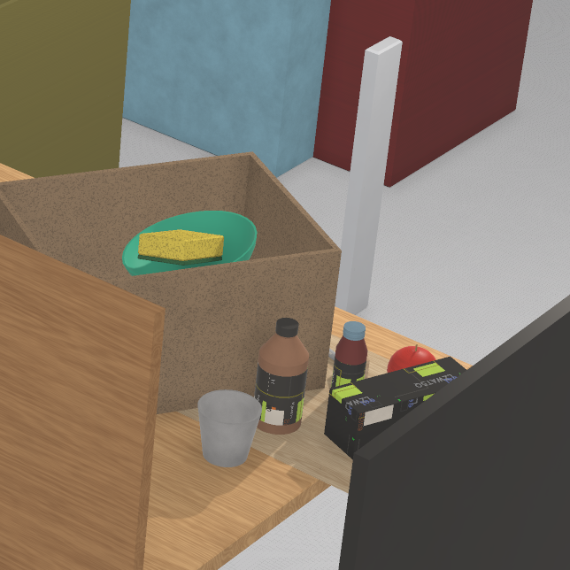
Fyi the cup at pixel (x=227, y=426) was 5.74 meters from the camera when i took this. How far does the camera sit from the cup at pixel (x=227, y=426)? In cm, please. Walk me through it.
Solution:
Depth ≈ 574.0 cm (from the question)
There's nothing to calculate: the depth is 574.0 cm.
